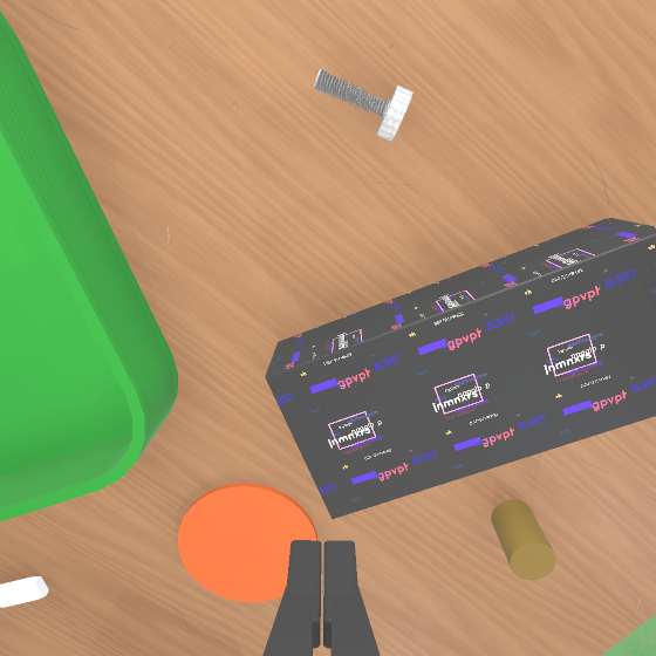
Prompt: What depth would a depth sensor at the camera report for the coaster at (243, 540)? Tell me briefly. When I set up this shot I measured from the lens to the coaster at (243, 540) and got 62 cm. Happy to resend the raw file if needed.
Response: Using the given value, 62 cm.

